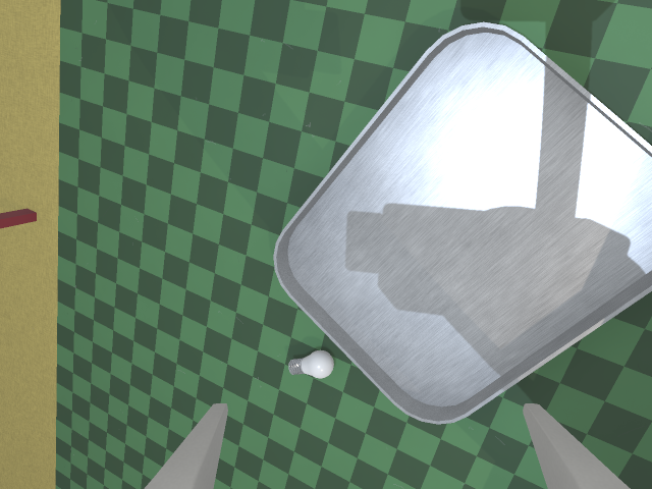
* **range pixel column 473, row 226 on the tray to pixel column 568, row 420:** 16.2 centimetres
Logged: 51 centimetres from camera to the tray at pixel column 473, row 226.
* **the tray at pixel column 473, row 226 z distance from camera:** 51 centimetres
